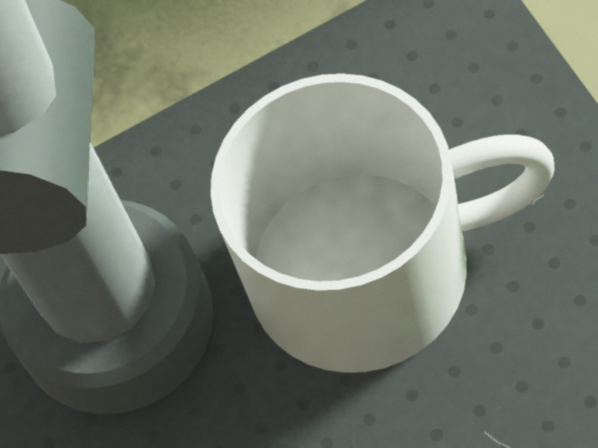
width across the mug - 4.2 inches
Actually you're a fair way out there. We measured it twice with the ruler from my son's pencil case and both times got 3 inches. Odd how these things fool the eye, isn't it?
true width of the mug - 3 inches
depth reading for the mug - 20.4 inches
